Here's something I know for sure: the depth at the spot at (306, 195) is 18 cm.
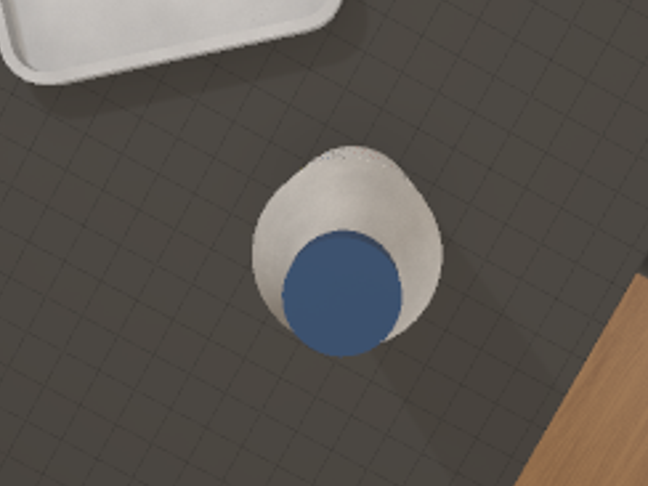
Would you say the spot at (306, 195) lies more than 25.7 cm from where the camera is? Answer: No.
